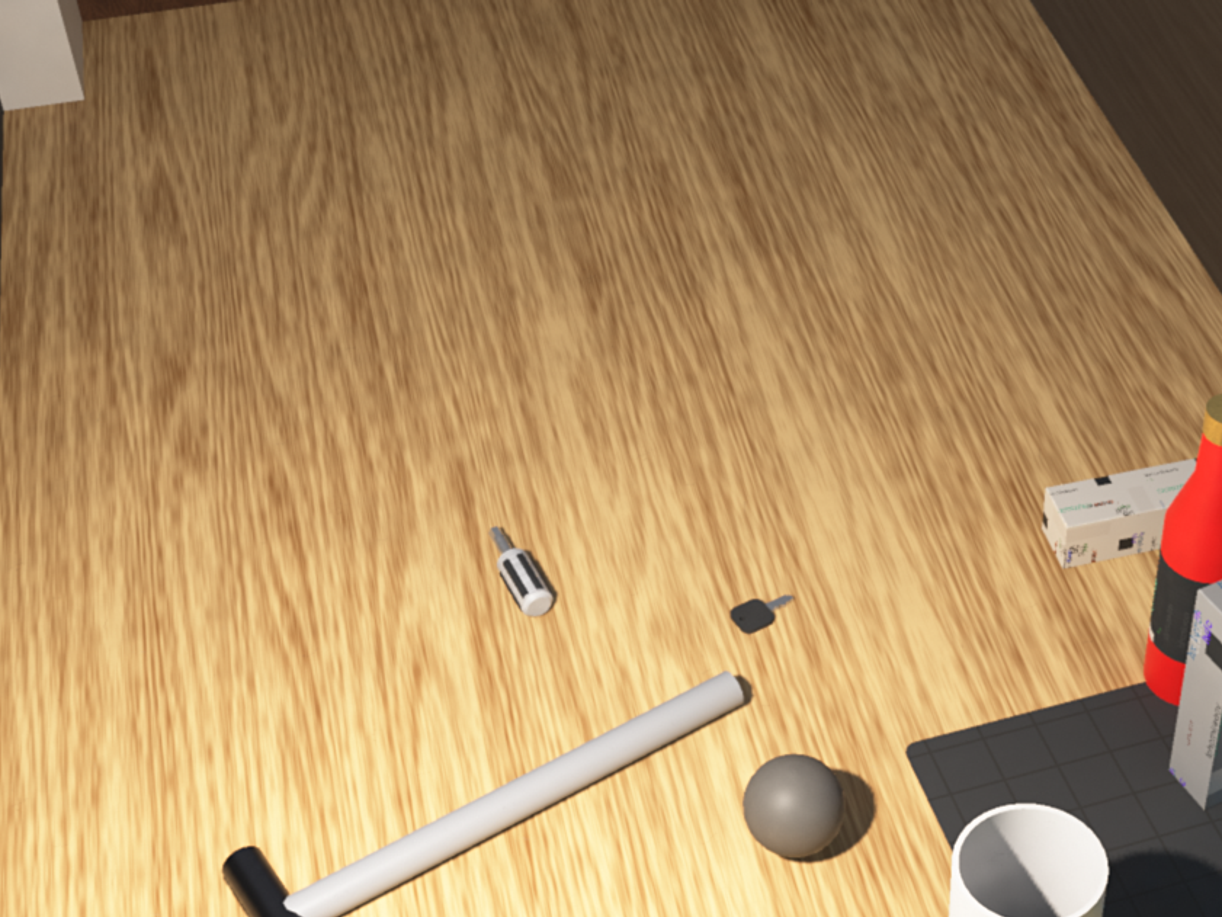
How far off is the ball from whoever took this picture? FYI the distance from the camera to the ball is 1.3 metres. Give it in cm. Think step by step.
Distance from the camera = 130.0 cm (as stated)
There's nothing to calculate: the depth is 130.0 cm.
